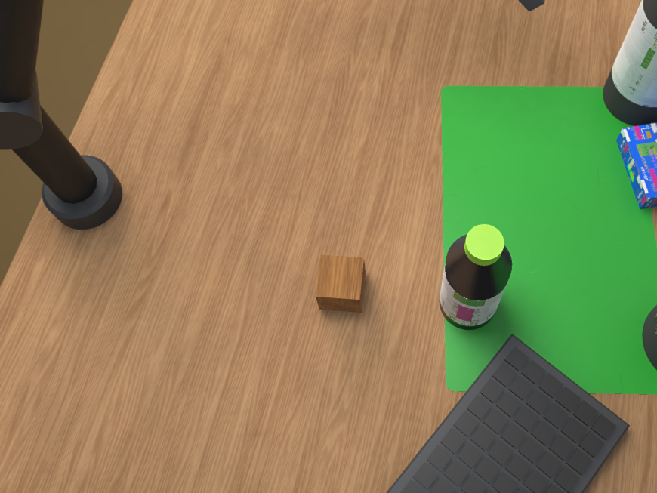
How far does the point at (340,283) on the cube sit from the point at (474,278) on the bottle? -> 14.5 centimetres
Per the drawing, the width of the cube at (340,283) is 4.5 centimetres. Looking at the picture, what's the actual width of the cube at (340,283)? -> 4.5 centimetres
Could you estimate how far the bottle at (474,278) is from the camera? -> 63.1 centimetres
